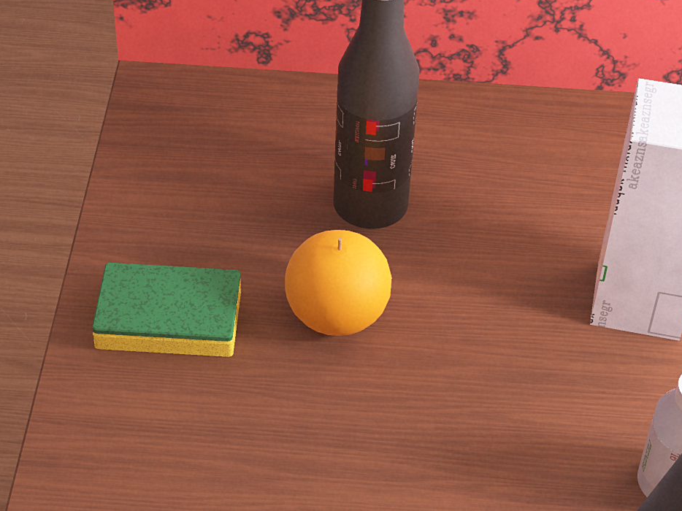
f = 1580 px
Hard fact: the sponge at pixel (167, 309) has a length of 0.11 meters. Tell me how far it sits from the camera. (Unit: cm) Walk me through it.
True size = 11.0 cm (as stated)
Endpoints: (96, 305), (237, 313)
Size in the image = √((237 − 96)² + (313 − 305)²) = 141 px
Distance from the camera = focal length × true size ÷ size in the image = 1580 × 11.0 ÷ 141 = 123.3 cm
